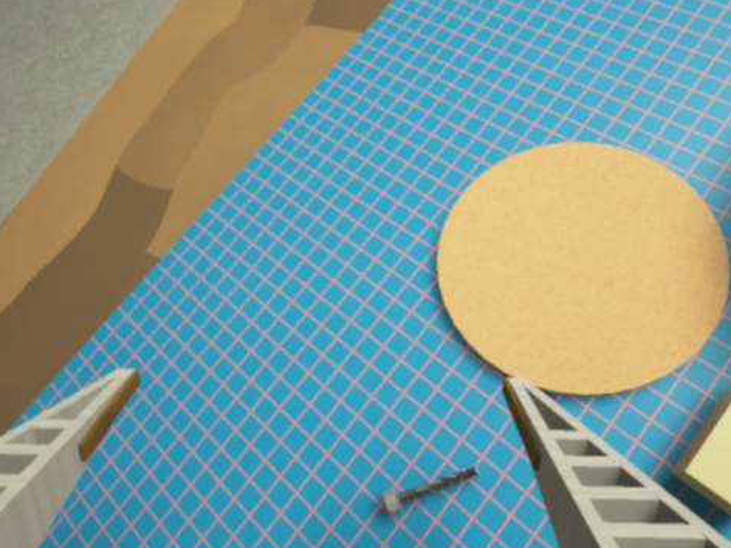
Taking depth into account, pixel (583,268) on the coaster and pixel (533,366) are 4cm apart.
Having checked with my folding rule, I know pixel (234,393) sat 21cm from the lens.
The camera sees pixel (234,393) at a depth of 21cm.
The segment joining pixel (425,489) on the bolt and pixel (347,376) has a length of 4.9cm.
